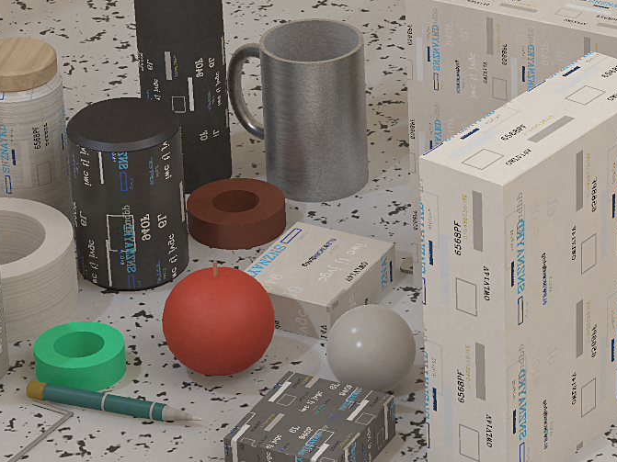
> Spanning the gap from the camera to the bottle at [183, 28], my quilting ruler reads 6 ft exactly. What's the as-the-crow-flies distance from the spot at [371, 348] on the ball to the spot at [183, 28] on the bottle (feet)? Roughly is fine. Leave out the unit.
1
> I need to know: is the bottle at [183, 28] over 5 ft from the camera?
Yes
